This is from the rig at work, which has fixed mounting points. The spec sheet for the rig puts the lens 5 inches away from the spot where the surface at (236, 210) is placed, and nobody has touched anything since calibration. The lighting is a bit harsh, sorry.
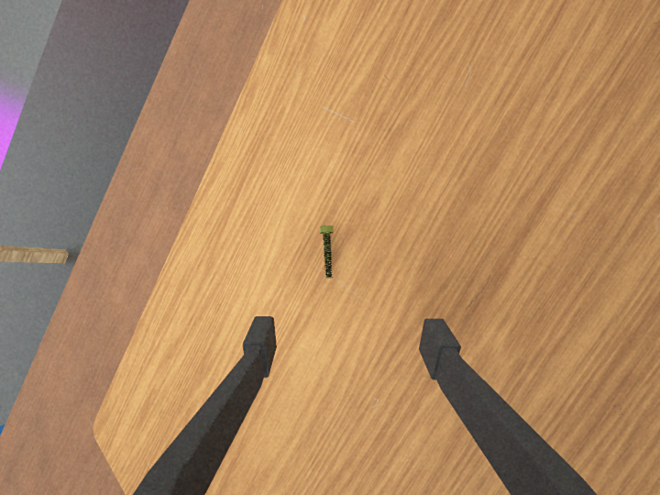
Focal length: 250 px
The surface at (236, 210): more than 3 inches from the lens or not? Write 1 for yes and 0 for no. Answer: 1
